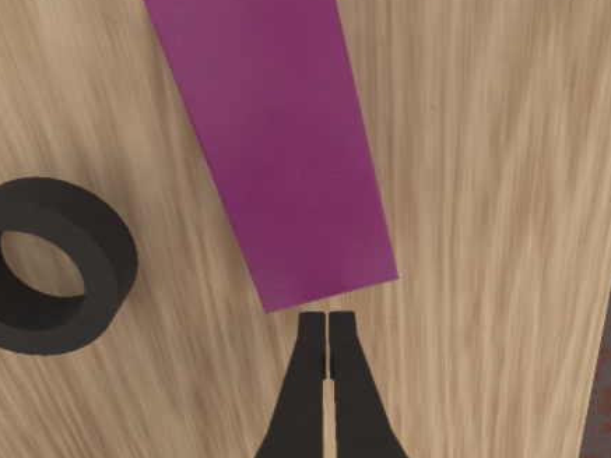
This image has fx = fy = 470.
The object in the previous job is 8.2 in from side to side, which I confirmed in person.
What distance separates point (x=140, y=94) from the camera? Approx. 5.2 in
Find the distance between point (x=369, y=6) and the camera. Approx. 4.9 in
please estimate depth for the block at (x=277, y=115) Approx. 4.4 in
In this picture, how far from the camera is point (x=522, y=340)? Approx. 6.7 in
